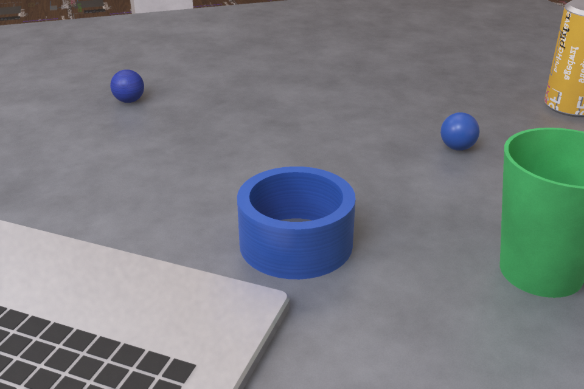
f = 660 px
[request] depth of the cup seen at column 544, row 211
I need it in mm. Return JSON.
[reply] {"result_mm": 459}
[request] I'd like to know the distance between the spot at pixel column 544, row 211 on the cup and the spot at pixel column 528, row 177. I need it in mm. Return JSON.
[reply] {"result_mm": 27}
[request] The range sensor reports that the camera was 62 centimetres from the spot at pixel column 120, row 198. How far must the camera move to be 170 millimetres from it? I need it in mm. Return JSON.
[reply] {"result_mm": 450}
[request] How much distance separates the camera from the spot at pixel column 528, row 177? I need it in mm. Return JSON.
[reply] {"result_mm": 451}
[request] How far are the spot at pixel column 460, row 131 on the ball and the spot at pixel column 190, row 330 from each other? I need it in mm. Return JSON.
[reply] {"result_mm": 362}
